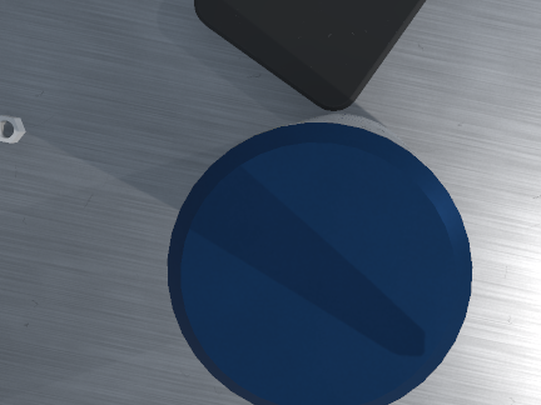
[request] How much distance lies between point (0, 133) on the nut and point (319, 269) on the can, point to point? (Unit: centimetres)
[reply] 17.8
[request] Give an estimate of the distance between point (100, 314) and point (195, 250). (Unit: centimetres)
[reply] 15
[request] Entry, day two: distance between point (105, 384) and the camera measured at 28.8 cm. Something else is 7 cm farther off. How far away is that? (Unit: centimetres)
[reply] 35.8
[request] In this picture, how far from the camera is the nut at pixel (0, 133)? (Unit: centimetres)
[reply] 27.5
